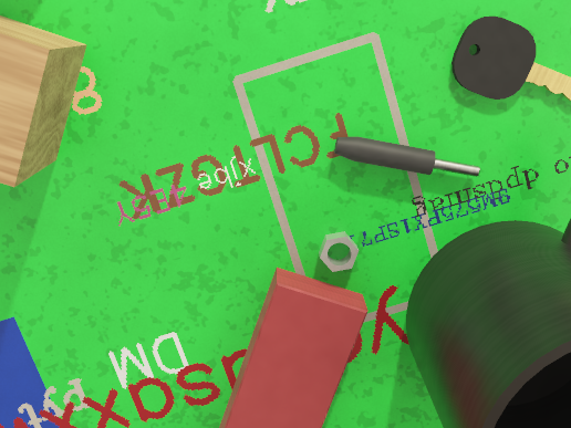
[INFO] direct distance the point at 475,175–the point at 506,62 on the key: 0.04m.
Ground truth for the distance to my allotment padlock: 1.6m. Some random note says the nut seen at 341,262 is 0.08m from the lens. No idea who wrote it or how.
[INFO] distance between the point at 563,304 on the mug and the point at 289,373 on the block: 0.11m.
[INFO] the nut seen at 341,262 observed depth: 0.27m.
